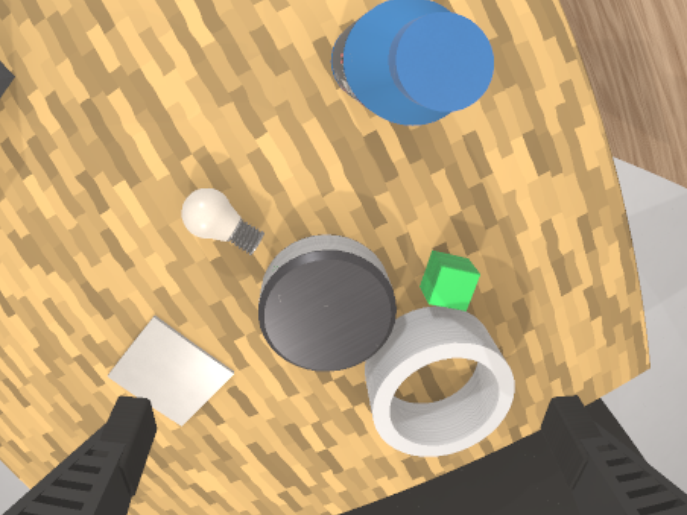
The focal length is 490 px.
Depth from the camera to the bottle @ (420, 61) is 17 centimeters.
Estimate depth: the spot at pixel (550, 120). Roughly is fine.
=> Roughly 37 centimeters
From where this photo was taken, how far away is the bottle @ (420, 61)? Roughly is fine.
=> 17 centimeters
